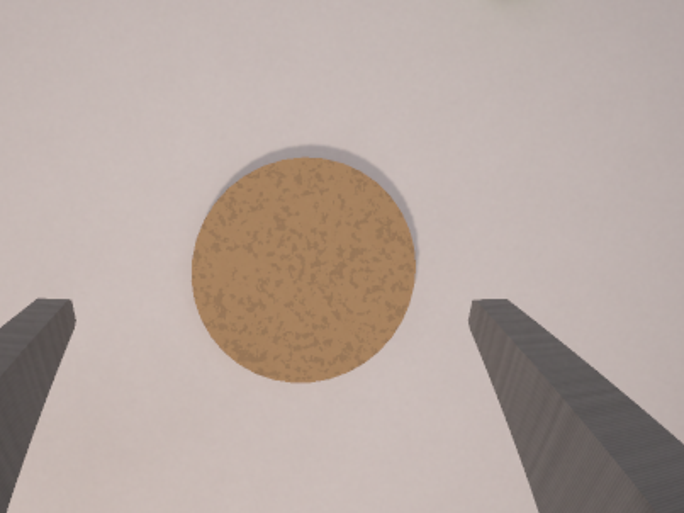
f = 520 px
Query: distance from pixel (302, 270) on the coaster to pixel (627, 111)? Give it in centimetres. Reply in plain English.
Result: They're about 19.3 cm apart.
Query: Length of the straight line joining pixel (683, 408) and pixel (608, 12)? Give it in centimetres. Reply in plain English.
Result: About 24.9 cm apart.
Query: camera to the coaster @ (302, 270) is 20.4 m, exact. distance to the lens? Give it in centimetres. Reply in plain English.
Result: That 20.4 m doesn't fit this picture. I'd estimate 20.4 cm.
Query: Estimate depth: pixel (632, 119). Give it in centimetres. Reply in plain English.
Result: Approximately 24.4 cm.
